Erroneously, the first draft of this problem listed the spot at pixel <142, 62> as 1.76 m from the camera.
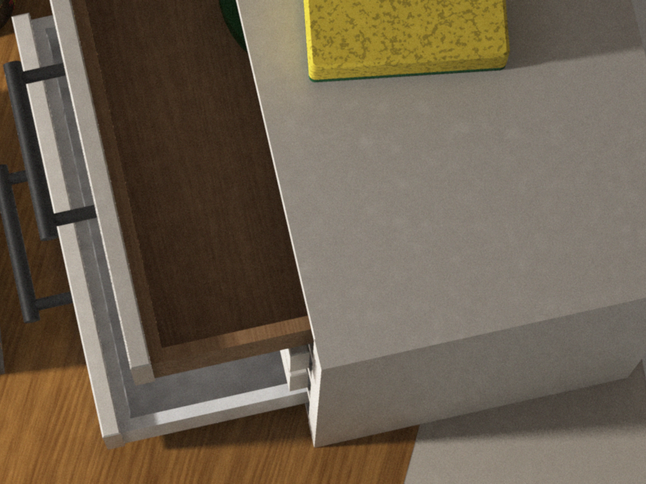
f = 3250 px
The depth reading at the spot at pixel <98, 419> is 2.11 m.
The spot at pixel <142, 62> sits 1.95 m from the camera.
